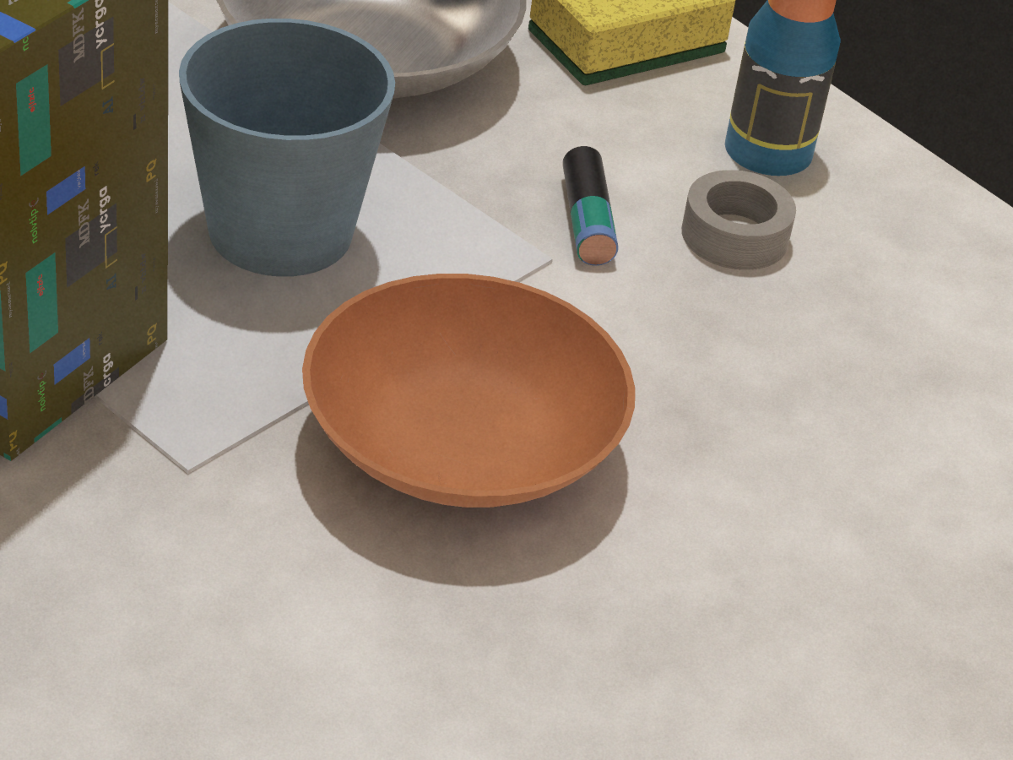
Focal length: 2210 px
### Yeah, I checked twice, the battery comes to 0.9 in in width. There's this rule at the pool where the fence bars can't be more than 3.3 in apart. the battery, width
0.9 in.

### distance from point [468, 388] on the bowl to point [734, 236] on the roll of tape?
~7.7 in.

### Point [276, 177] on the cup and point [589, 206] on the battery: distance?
~7.7 in.

